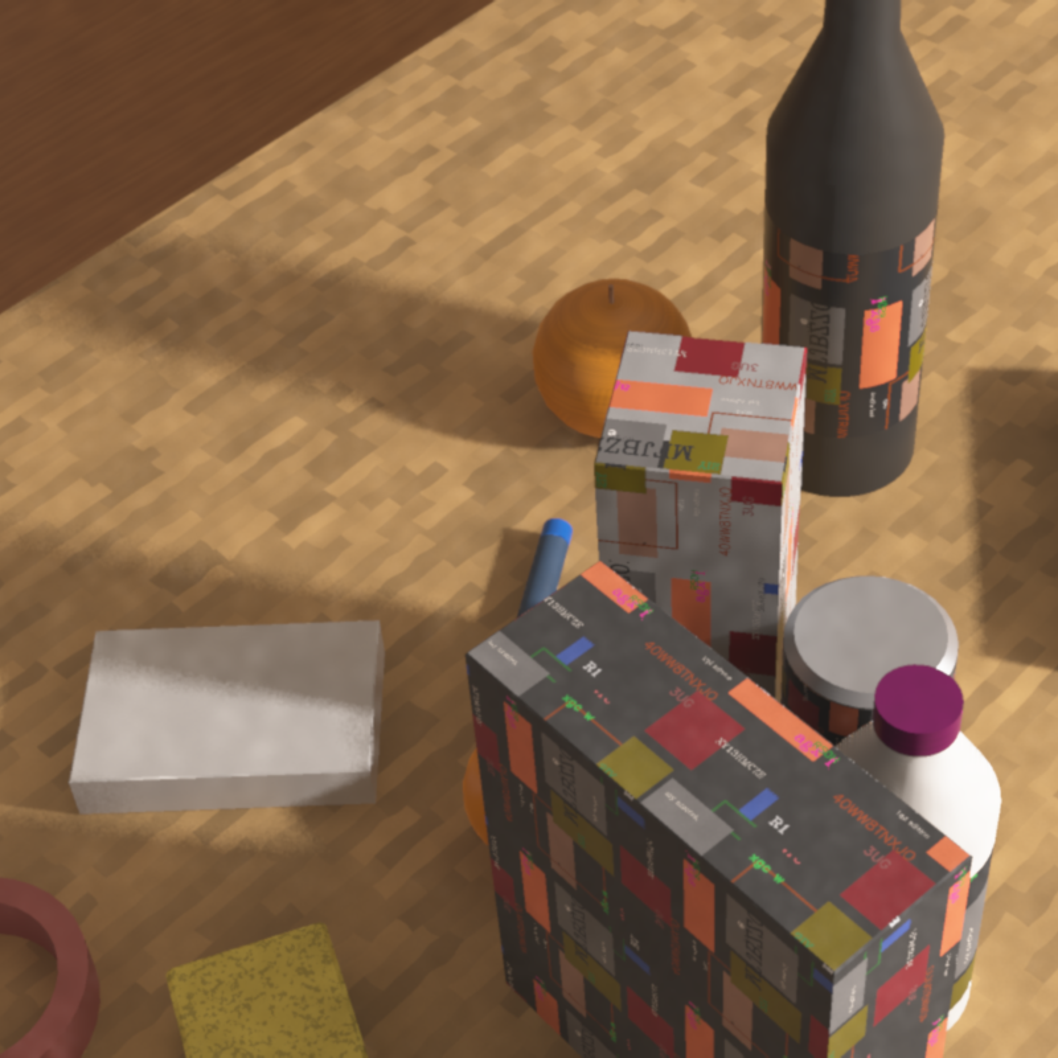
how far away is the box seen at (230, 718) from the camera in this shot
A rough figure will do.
Looks like 94 cm.
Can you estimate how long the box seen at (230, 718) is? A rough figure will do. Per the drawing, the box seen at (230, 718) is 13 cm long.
Based on your figure, 13 cm.
